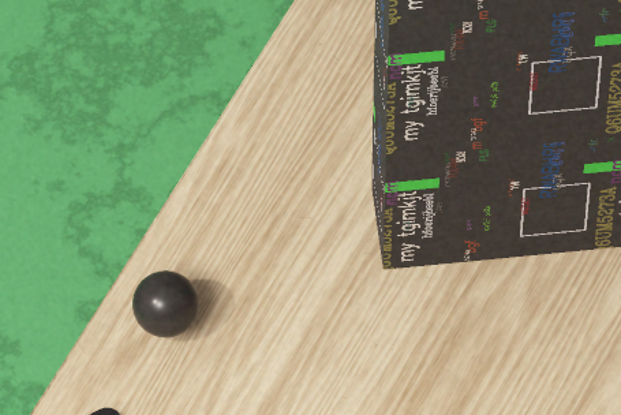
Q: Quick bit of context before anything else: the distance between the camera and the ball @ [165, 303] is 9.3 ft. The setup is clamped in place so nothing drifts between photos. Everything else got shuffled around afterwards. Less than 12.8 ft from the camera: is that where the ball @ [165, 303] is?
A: Yes
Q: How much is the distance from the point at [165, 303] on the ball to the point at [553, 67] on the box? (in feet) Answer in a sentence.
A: I get 0.9 ft.
